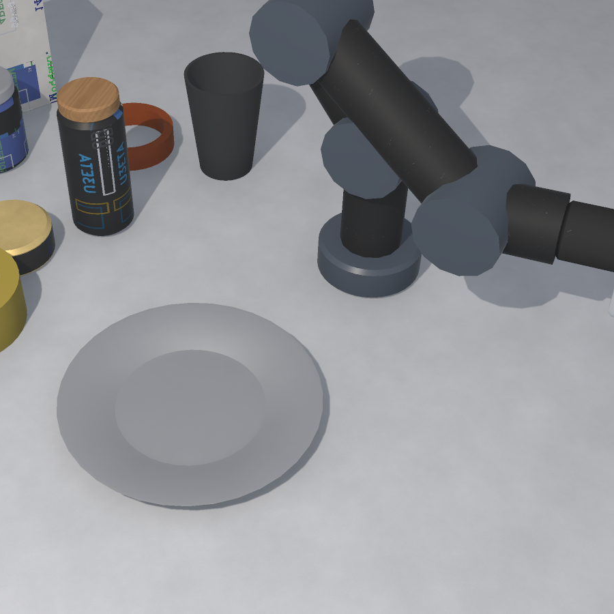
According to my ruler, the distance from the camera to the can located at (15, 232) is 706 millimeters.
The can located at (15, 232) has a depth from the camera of 706 millimeters.
